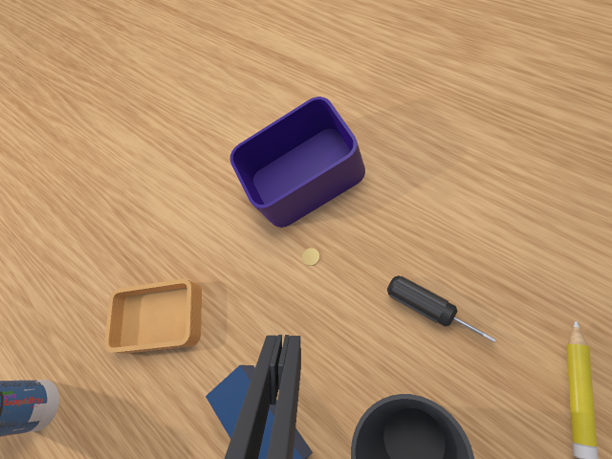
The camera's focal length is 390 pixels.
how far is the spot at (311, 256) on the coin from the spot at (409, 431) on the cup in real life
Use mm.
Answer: Roughly 175 mm.
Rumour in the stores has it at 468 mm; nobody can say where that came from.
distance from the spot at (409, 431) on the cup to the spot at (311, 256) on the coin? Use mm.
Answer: Somewhere around 175 mm.
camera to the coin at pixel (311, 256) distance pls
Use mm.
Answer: 394 mm.
